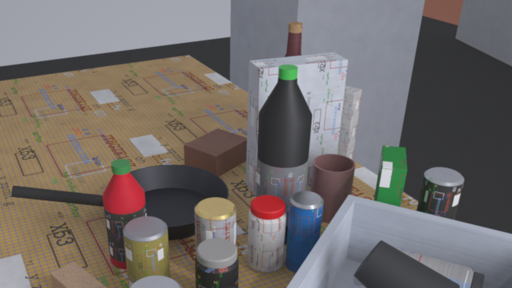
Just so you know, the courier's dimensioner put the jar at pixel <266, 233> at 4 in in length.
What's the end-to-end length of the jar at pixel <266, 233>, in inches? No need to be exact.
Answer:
4 in.
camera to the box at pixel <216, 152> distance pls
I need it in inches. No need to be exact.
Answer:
37 in.
